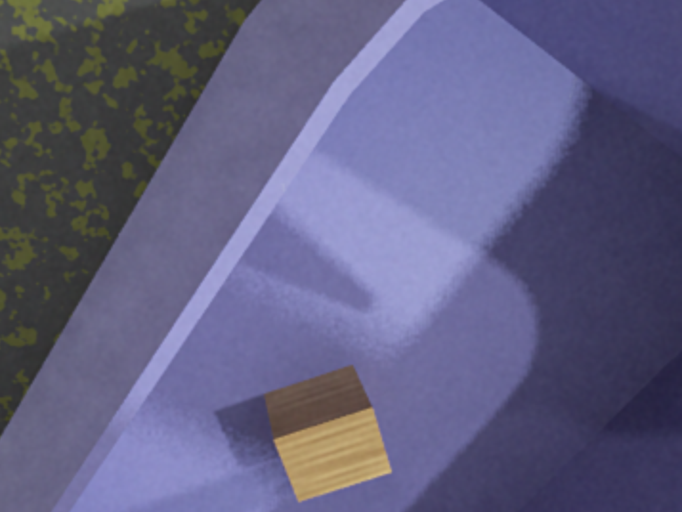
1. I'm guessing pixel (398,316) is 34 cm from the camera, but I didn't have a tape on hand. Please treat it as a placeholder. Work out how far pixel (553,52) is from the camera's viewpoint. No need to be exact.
15 cm
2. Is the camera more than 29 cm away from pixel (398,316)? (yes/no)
No
